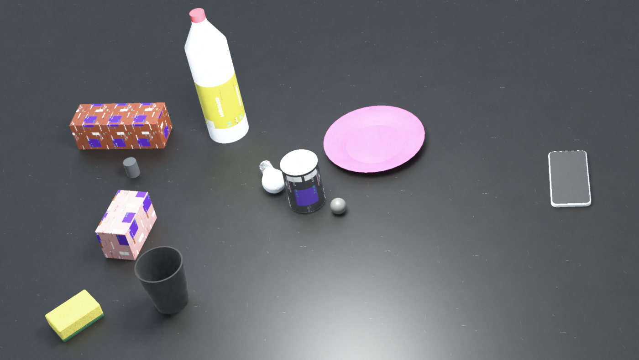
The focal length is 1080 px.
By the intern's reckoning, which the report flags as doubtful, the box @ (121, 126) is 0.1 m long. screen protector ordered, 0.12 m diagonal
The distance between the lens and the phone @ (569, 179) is 2.1 m.
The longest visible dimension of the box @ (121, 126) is 0.22 m.
